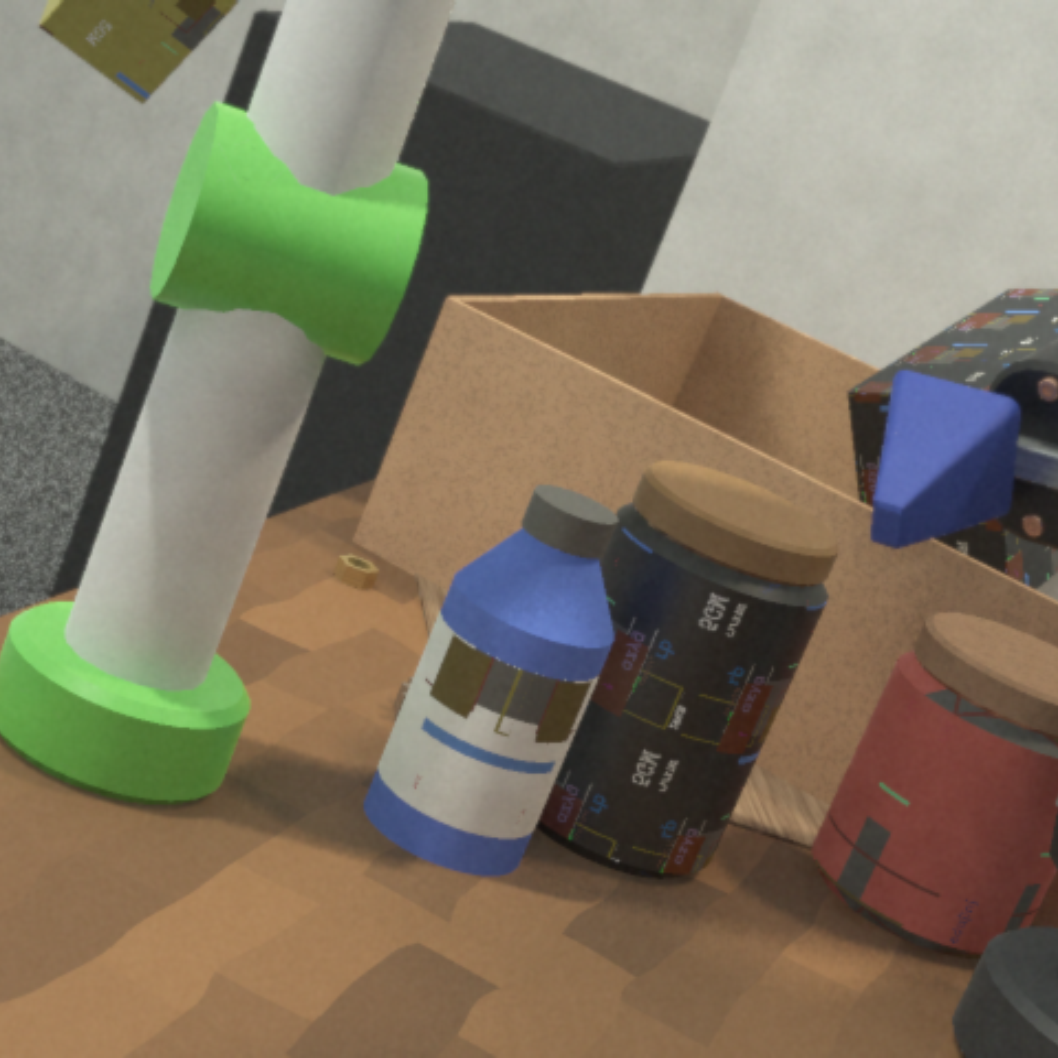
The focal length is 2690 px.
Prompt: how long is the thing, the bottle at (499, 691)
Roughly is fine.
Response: About 0.13 meters, I think.

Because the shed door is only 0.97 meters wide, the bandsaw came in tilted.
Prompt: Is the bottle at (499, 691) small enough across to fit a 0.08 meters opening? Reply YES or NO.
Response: YES

